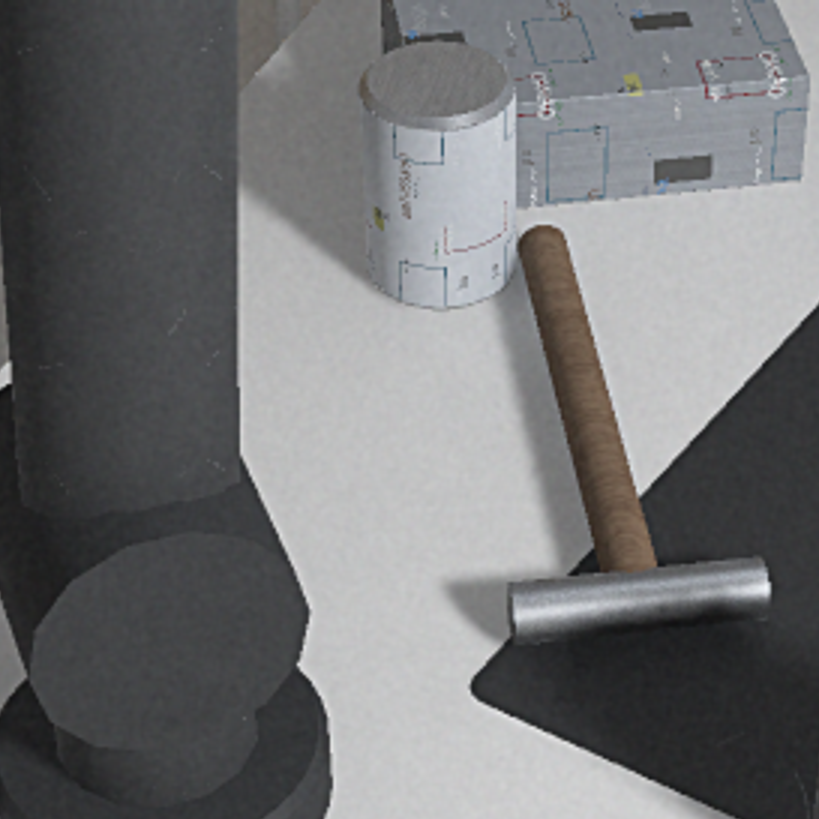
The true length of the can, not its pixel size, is 0.125 meters.
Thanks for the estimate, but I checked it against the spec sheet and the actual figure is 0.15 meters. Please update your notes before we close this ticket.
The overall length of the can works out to 0.15 meters.
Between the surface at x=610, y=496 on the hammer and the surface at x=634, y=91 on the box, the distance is 0.325 meters.
